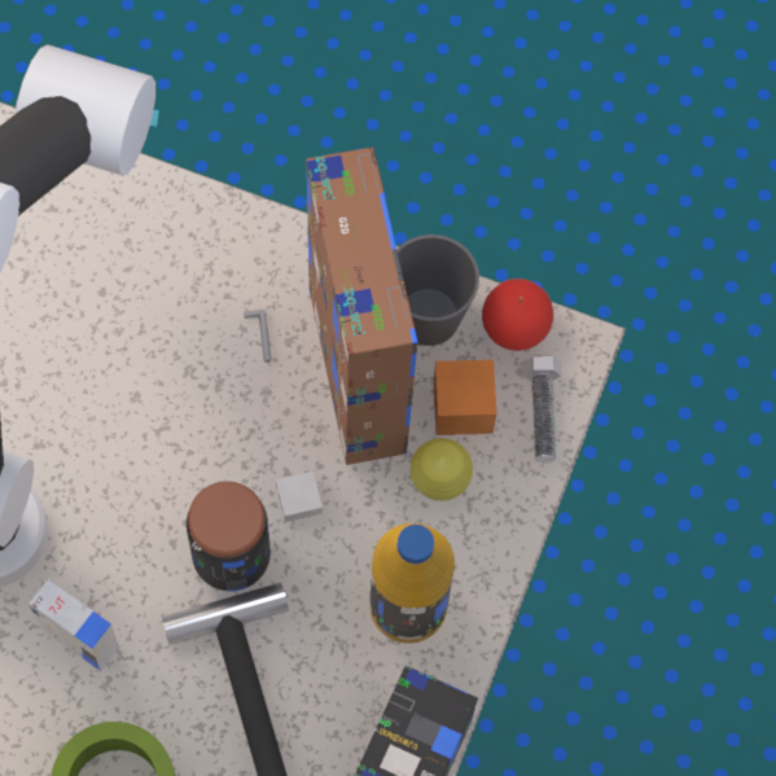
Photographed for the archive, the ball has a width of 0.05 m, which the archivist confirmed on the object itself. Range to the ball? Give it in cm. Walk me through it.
Actual size ≈ 5.0 cm, as given
Opposite edges: (419, 447), (463, 491)
Size in the image = √((463 − 419)² + (491 − 447)²) = 62 px
Focal length ≈ 2340 px
Depth = focal length × actual size / size in the image = 2340 × 5.0 / 62 = 188.7 cm
